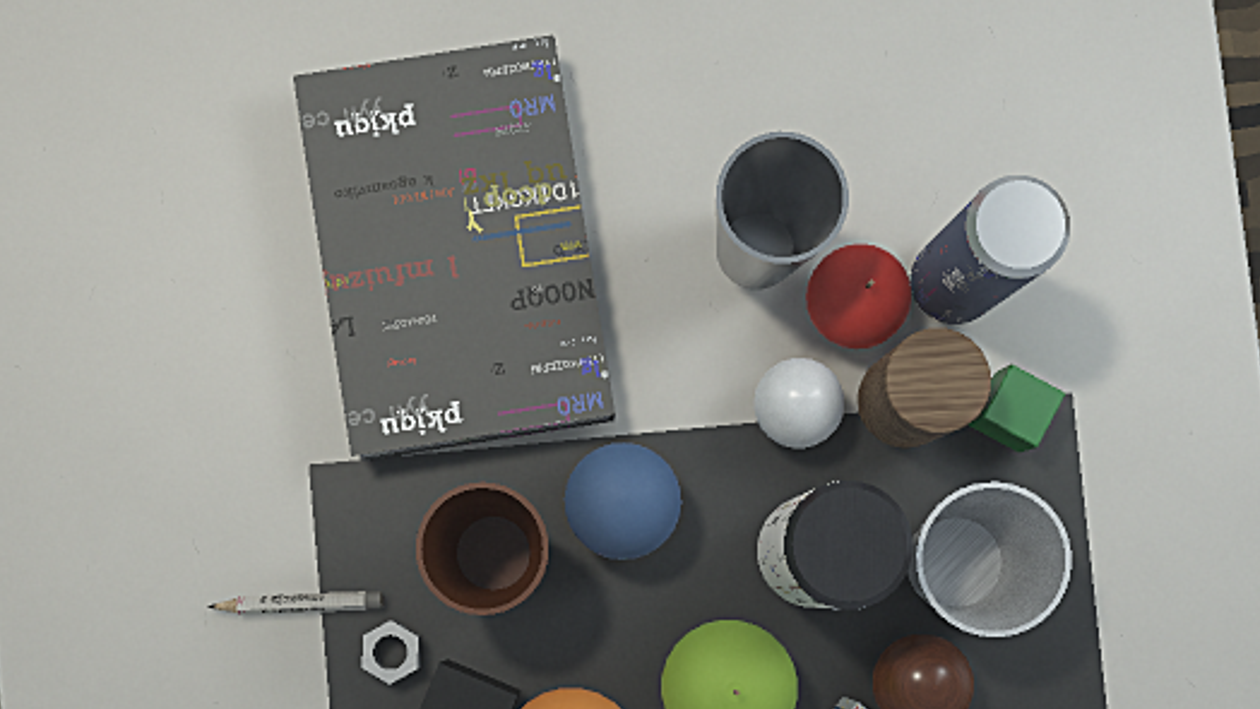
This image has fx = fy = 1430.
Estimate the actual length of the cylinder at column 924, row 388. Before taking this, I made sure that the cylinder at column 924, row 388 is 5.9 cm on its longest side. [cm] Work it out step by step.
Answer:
Actual size = 5.9 cm (from the question)
There's nothing to calculate: the length is 5.9 cm.
